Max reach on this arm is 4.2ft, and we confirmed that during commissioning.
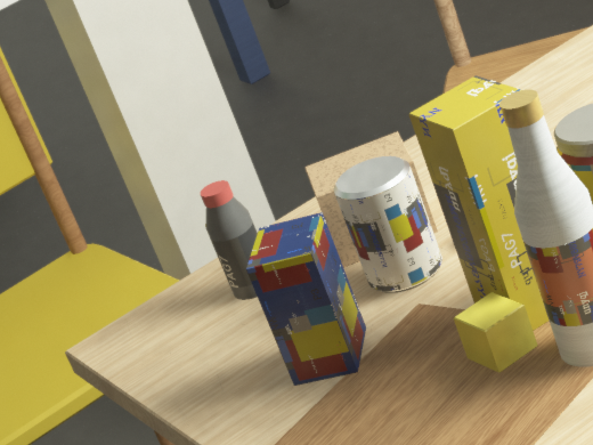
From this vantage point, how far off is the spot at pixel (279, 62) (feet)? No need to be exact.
15
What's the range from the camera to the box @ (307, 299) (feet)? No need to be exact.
5
